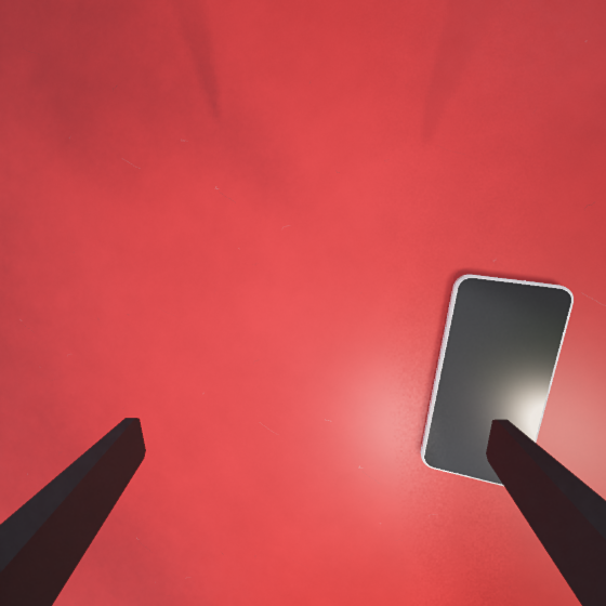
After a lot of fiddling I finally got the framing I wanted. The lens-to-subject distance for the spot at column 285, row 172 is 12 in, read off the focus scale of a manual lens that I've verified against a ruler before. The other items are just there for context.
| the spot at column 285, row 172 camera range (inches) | 12 |
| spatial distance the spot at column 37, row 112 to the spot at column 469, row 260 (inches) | 19.3 |
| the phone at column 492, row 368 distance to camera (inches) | 10.9 |
